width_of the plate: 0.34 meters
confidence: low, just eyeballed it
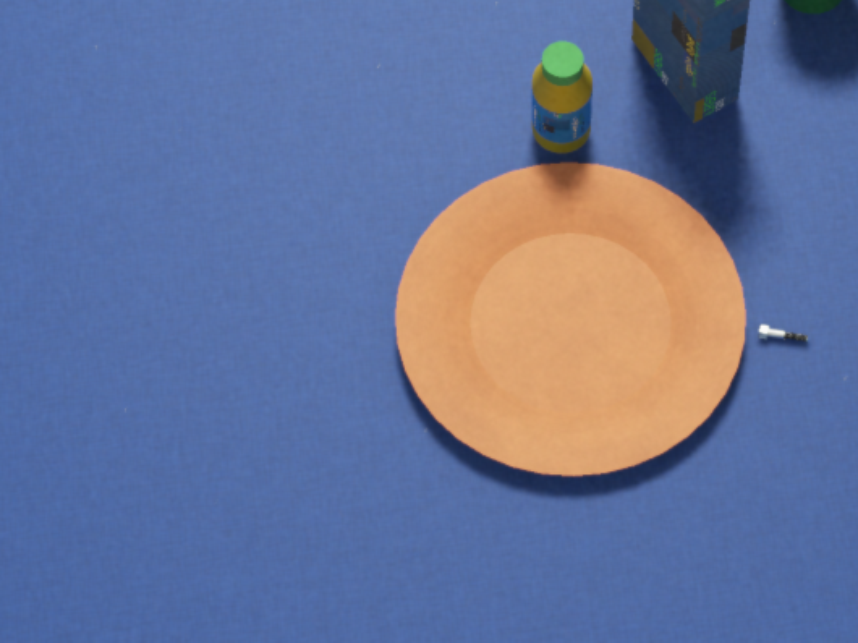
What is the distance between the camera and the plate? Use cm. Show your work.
True span ≈ 24.9 cm
Opposite edges: (397, 306), (743, 331)
Apparent span = sqrt((743 - 397)^2 + (331 - 306)^2) = 347 px
Focal length ≈ 3140 px
Distance from the camera = focal length * true span / apparent span = 3140 * 24.9 / 347 = 225.3 cm
